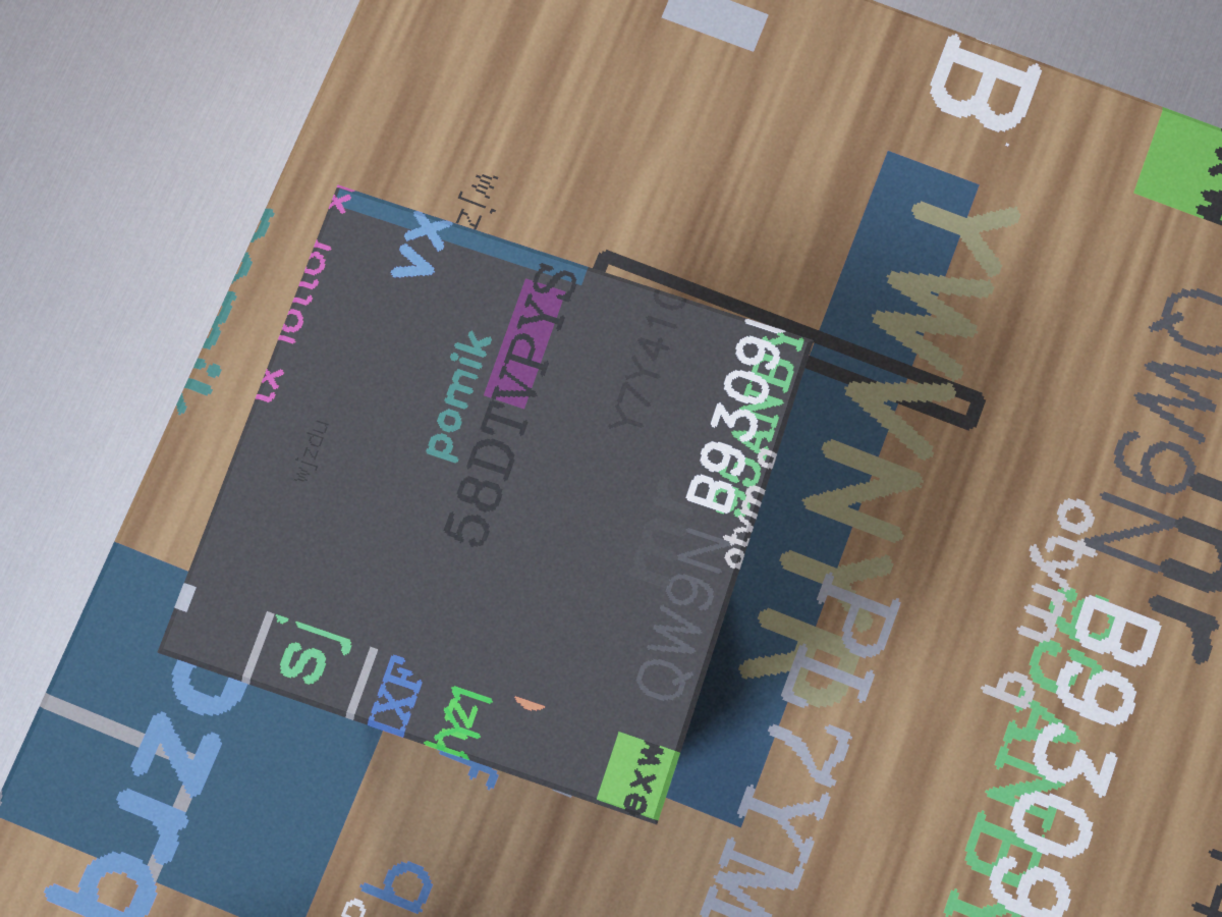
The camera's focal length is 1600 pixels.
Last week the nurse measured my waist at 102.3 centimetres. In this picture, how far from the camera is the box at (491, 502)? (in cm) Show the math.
True size ≈ 7.1 cm
Opposite edges: (248, 415), (734, 582)
Size in the image = sqrt((734 - 248)^2 + (582 - 415)^2) = 514 px
Depth = focal length * true size / size in the image = 1600 * 7.1 / 514 = 22.1 cm
